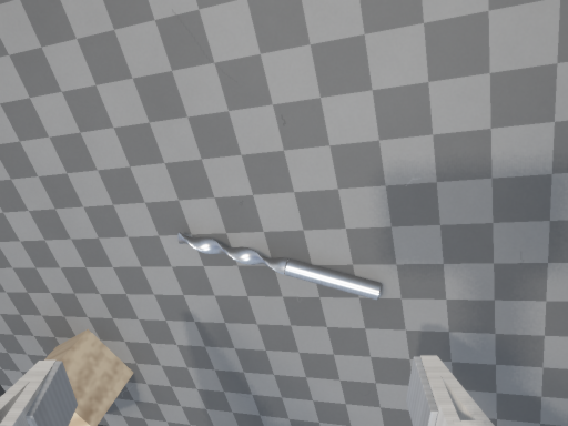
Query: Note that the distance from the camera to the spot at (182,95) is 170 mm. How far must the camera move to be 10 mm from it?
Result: 160 mm
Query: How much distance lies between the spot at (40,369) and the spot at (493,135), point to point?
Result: 155 mm
